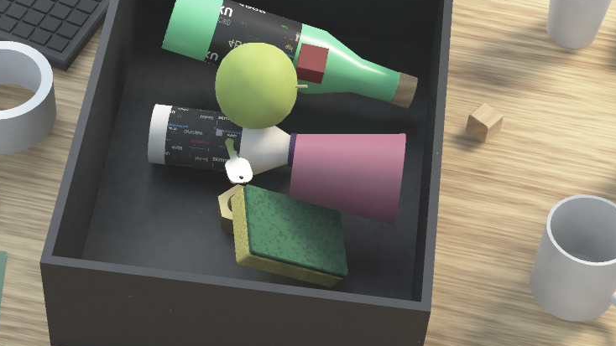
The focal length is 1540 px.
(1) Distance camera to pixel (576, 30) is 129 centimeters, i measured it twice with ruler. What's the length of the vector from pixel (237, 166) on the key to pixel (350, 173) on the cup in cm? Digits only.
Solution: 10
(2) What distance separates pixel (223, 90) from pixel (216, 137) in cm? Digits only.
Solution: 5
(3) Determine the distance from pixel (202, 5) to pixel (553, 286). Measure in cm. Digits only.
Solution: 34
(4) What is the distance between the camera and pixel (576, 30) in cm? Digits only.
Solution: 129
